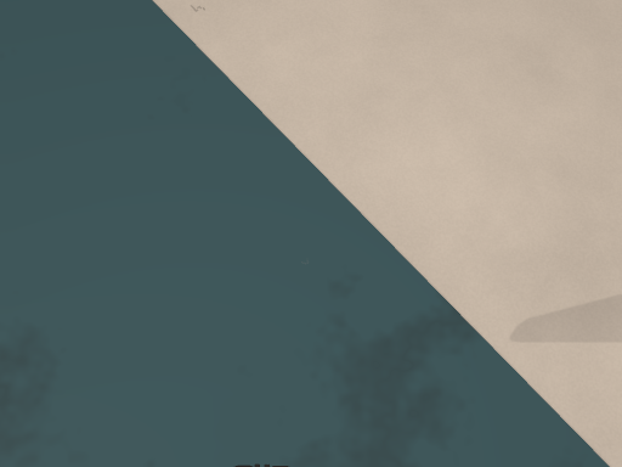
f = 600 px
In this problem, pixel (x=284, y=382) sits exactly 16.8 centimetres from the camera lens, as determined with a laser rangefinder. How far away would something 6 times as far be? 100.8 centimetres
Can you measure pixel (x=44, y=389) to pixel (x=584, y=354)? 15.2 centimetres
